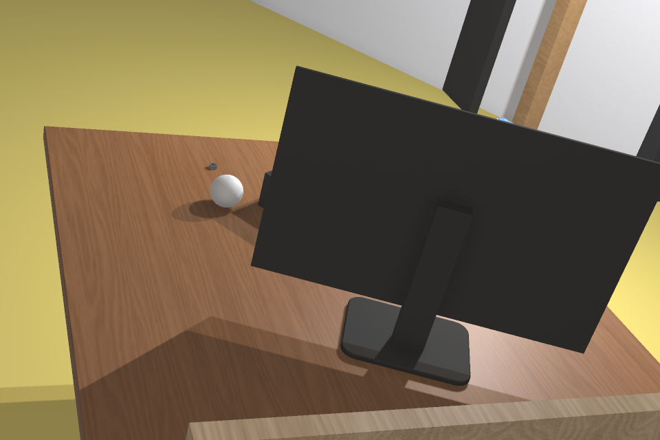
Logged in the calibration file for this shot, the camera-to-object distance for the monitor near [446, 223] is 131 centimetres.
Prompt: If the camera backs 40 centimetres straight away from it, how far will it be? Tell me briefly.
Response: It works out to 171 centimetres.

